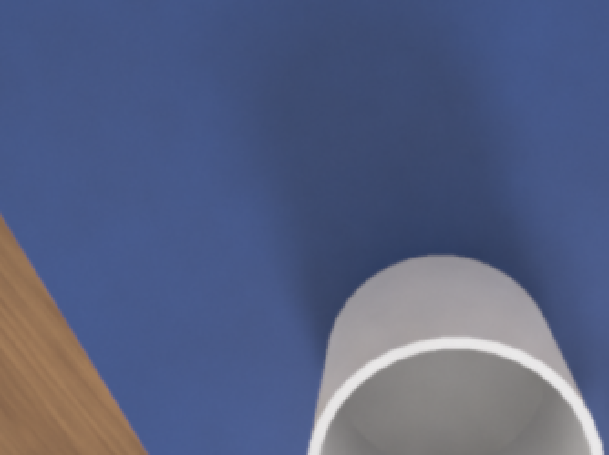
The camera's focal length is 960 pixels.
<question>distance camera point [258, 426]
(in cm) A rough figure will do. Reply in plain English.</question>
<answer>The z-distance from the camera to point [258, 426] is 36cm.</answer>
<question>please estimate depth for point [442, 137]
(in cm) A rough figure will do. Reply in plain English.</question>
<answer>Relative to the camera, point [442, 137] sits at a depth of 33cm.</answer>
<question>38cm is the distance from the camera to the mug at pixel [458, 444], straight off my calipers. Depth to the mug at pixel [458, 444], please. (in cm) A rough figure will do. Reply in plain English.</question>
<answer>The range from the camera to the mug at pixel [458, 444] is 38cm.</answer>
